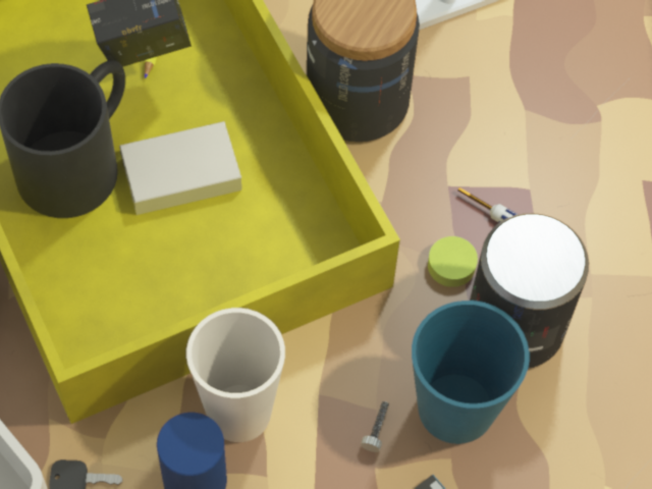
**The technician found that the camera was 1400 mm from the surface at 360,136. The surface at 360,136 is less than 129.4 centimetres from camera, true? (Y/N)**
N

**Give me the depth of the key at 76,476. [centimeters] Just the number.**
125.9

